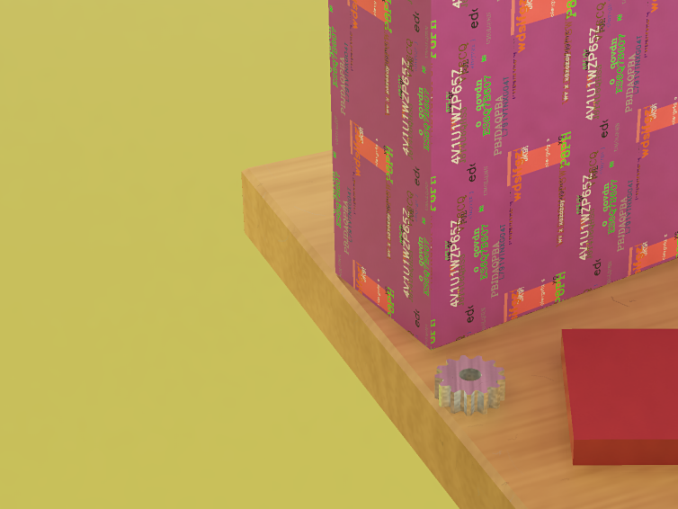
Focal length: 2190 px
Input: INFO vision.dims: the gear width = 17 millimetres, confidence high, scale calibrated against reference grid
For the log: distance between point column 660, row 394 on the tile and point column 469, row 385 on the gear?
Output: 46 millimetres
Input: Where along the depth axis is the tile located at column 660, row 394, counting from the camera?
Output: 526 millimetres
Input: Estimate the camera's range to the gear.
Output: 531 millimetres
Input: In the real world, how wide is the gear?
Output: 17 millimetres
